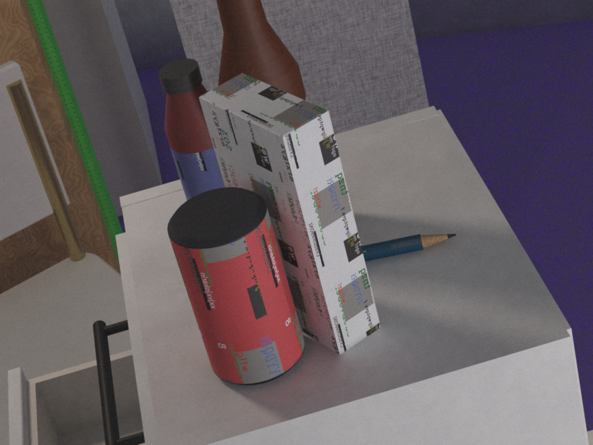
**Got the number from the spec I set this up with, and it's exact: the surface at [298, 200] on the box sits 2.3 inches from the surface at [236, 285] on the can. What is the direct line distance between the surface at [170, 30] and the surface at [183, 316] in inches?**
107.5 inches

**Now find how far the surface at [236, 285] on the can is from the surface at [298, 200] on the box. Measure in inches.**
2.3 inches

